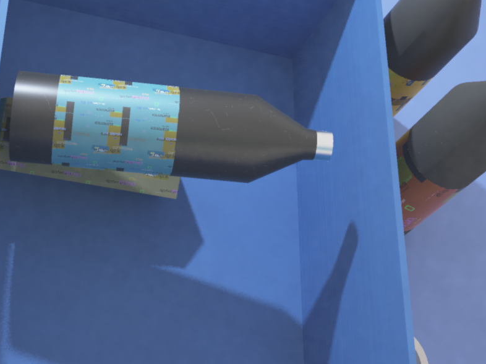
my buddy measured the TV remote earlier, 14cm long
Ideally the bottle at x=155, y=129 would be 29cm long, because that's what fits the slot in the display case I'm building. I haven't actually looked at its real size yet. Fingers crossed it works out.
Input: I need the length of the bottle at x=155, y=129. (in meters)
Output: 0.311
